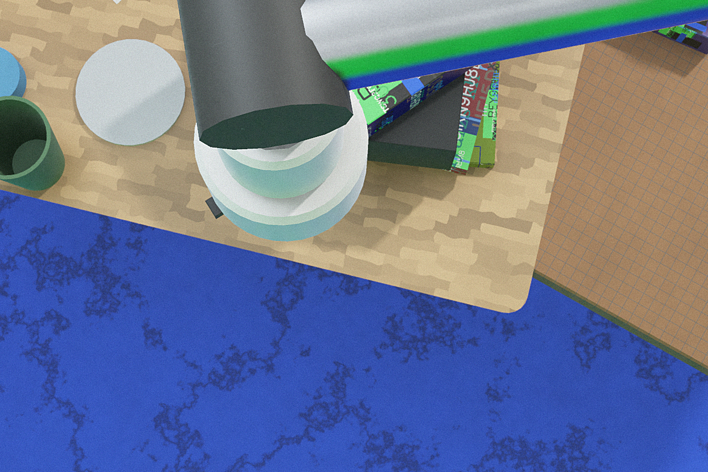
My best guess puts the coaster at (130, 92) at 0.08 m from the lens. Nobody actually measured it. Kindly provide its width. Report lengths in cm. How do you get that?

Distance ≈ 109.2 cm
Endpoints: (76, 92), (185, 92)
Apparent size = 185 - 76 = 109 px
Focal length ≈ 1310 px
True size = distance * apparent size / focal length = 109.2 * 109 / 1310 = 9.1 cm
